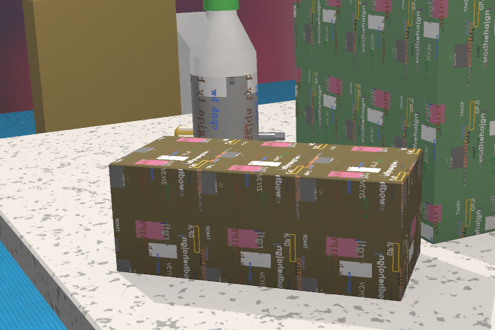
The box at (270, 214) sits 19.1 inches from the camera.
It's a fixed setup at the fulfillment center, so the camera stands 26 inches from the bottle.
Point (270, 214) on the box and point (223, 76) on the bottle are 8.5 inches apart.
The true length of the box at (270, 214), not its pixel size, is 7.6 inches.
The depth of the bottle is 26 inches.
